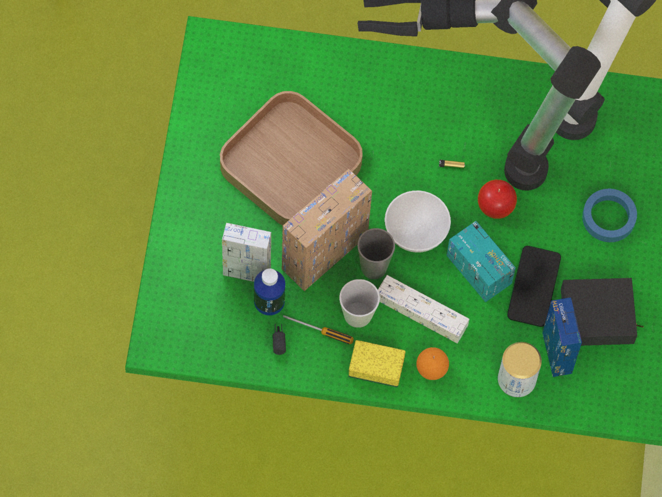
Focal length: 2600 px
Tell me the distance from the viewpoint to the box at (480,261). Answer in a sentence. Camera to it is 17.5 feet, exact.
It's 17.5 feet away.

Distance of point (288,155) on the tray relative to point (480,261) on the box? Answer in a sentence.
It comes to 1.6 feet.

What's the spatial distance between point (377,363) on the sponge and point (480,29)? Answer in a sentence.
It comes to 5.4 feet.

